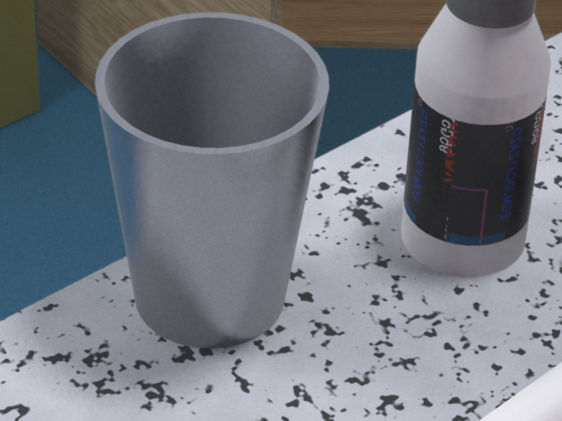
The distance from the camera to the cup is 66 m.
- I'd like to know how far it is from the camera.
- I think there's been a mix-up: it looks like 66 cm, not 66 m.
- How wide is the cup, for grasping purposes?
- 6.7 cm.
